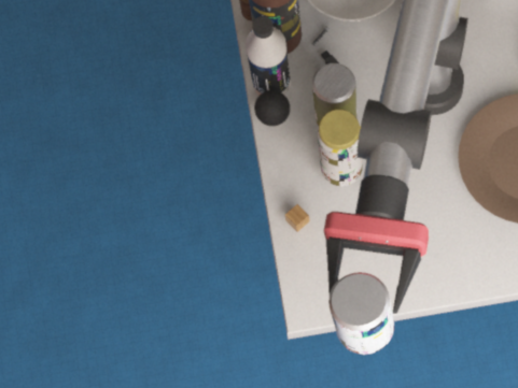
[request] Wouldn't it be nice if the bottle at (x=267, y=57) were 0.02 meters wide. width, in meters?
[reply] 0.06 meters
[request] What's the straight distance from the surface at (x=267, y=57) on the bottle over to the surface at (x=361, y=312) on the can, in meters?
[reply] 0.6 meters
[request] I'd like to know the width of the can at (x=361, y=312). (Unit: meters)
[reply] 0.07 meters
